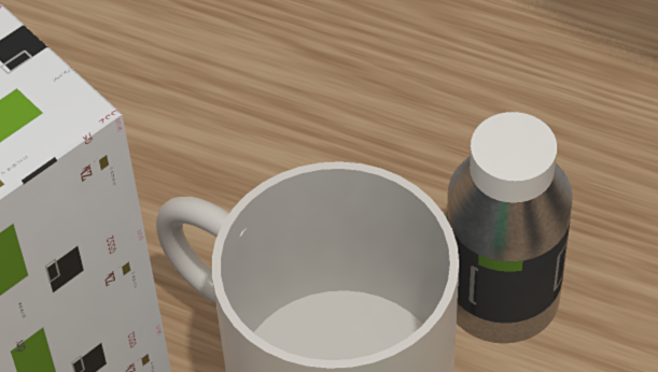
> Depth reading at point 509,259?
27.3 in
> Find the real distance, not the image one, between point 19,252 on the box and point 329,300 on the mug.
7.9 in
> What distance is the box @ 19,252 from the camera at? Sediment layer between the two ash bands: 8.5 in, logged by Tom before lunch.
22.5 in
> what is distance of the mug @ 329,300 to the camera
29.5 in
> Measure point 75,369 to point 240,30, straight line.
9.4 in
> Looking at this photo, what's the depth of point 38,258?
22.9 in
